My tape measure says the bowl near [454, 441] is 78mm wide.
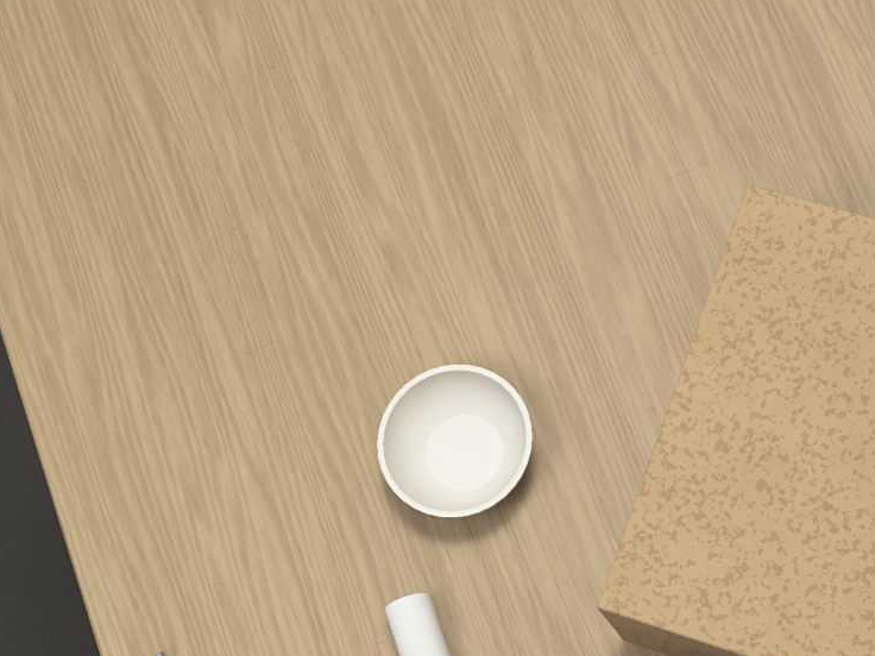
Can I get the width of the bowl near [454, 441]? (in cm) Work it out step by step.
Real size = 7.8 cm (as stated)
So the width is 7.8 cm.
